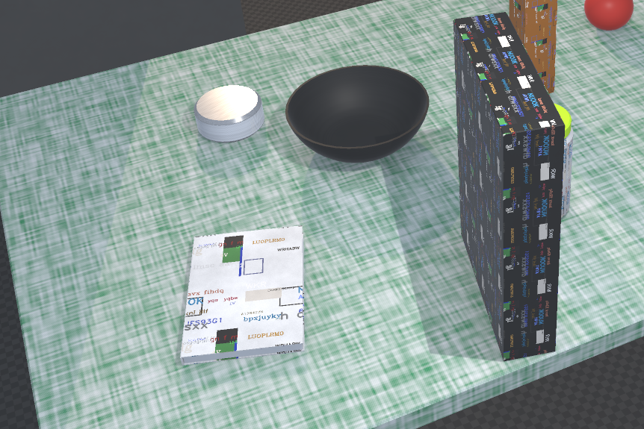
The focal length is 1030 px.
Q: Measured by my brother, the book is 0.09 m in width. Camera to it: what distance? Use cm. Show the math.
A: True size = 9.0 cm (from the question)
Endpoints: (187, 301), (303, 288)
Size in pixels = sqrt((303 - 187)^2 + (301 - 288)^2) = 117 px
Depth = focal length * true size / size in pixels = 1030 * 9.0 / 117 = 79.2 cm
